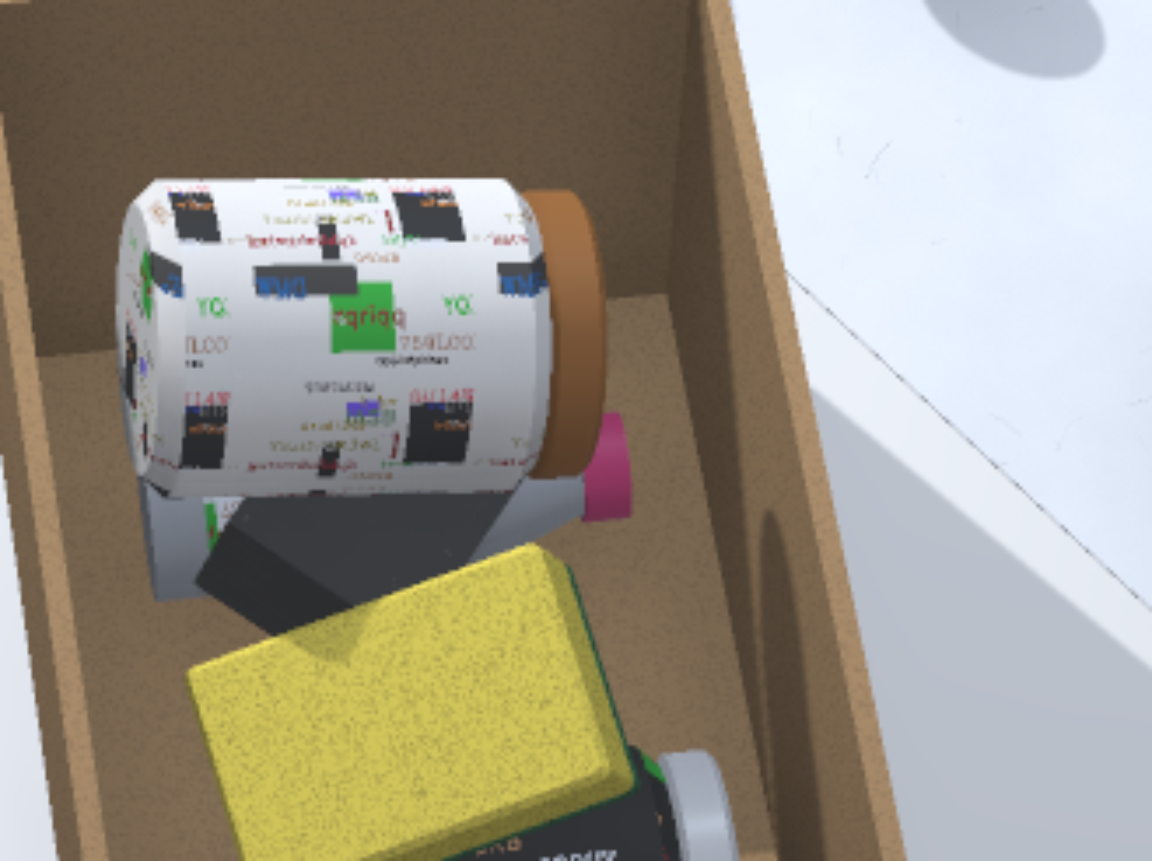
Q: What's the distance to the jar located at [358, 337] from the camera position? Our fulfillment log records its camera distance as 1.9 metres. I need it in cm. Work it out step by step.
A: Distance from the camera ≈ 190.0 cm (given)
So the depth is 190.0 cm.
